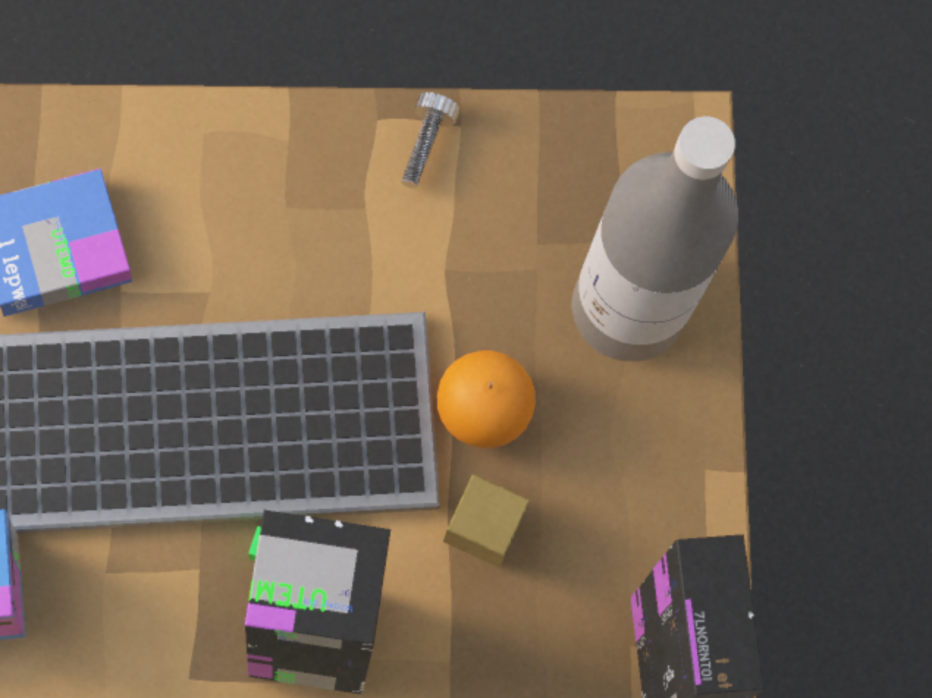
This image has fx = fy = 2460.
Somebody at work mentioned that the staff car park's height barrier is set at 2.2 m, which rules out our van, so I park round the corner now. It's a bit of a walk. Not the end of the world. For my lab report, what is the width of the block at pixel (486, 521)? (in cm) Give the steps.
Distance: about 154.1 cm
Edges: (457, 507), (514, 533)
Apparent size = sqrt((514 - 457)^2 + (533 - 507)^2) = 63 px
True size = distance * apparent size / focal length = 154.1 * 63 / 2460 = 3.9 cm
